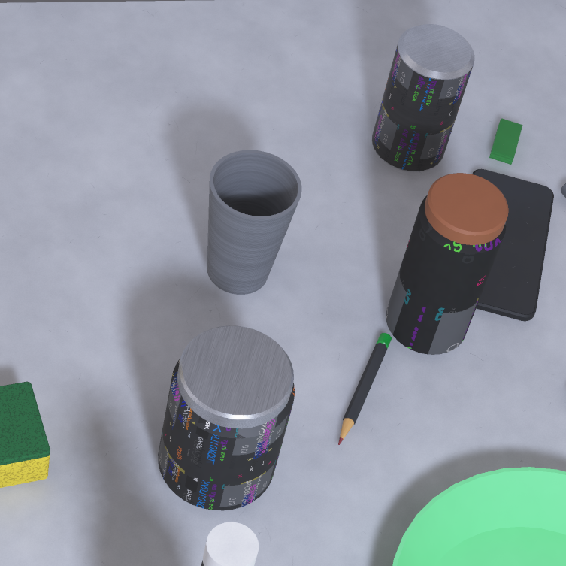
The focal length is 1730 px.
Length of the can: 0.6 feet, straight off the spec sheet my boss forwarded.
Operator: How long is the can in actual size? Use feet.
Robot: 0.6 feet
